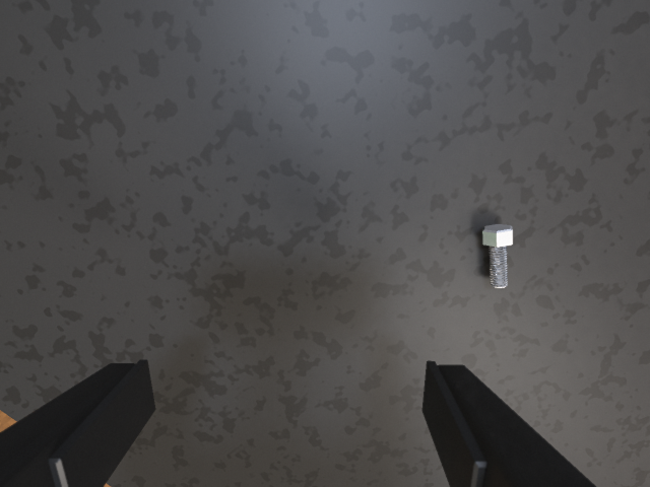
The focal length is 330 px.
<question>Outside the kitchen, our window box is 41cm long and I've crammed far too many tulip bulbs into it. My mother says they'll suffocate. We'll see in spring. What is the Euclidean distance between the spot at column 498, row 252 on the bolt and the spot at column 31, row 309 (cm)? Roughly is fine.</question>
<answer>Approximately 18cm.</answer>
